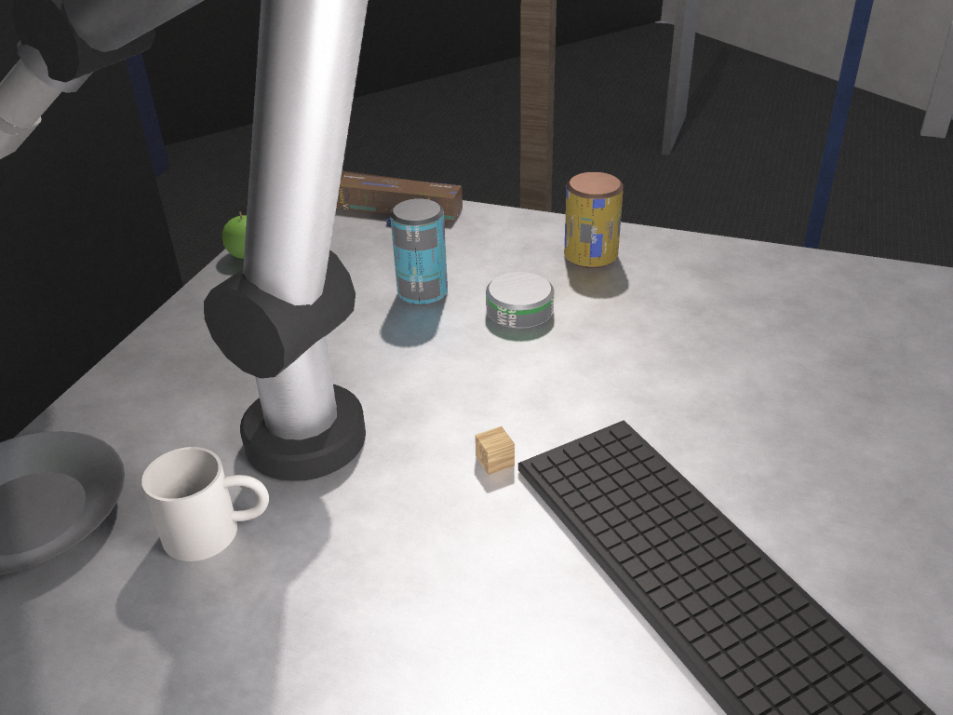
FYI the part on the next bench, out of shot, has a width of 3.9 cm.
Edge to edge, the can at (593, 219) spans 7.2 cm.
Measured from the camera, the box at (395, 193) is 135 cm away.
